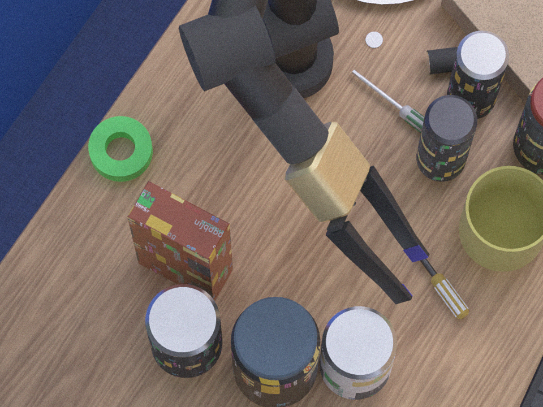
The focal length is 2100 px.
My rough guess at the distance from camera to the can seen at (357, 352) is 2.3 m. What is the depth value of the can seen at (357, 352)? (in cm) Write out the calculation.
True size ≈ 7.3 cm
Endpoints: (320, 347), (394, 358)
Size in the image = √((394 − 320)² + (358 − 347)²) = 75 px
Distance = focal length × true size ÷ size in the image = 2100 × 7.3 ÷ 75 = 204.4 cm
